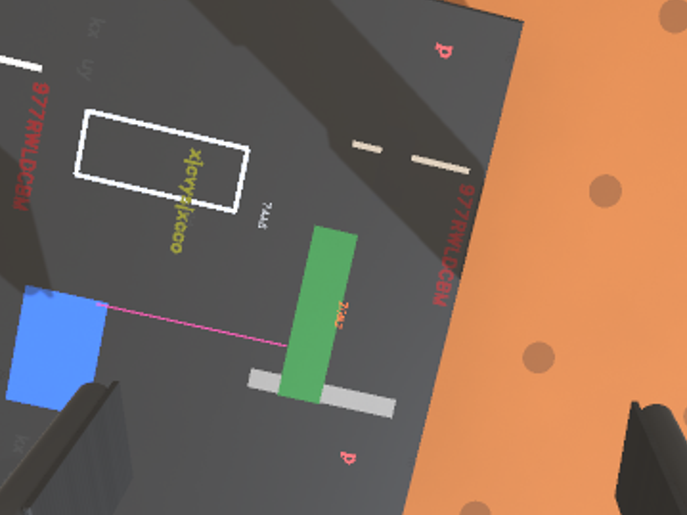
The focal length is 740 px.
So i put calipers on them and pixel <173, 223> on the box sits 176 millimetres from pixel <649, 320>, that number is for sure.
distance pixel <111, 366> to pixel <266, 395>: 46 millimetres.
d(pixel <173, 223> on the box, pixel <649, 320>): 176 millimetres.
